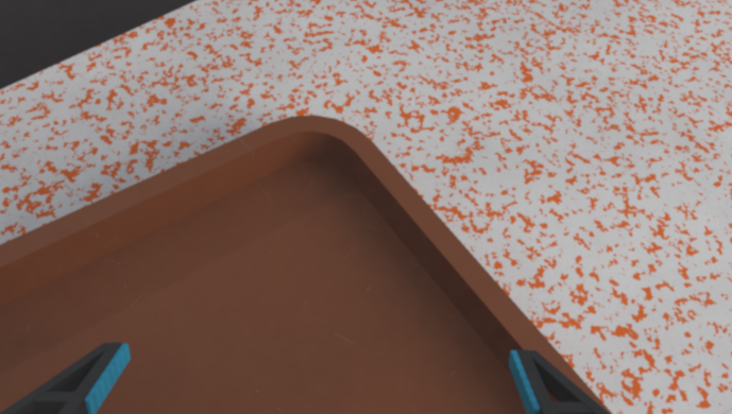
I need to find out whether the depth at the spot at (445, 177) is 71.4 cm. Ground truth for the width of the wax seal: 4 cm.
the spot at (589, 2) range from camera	24.4 cm.
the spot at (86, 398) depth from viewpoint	10.7 cm.
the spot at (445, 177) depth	18.5 cm.
